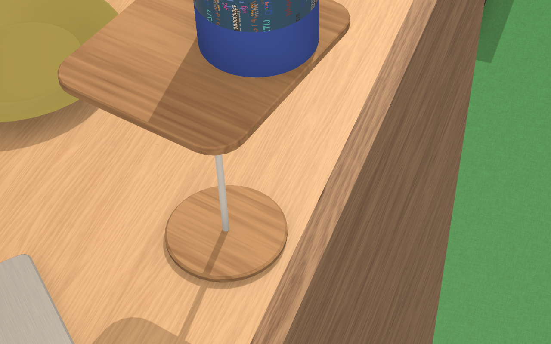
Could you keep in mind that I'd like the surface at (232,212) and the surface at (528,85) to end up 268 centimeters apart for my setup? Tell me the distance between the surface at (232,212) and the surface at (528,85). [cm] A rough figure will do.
160 centimeters.
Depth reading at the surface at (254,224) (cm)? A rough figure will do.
87 centimeters.
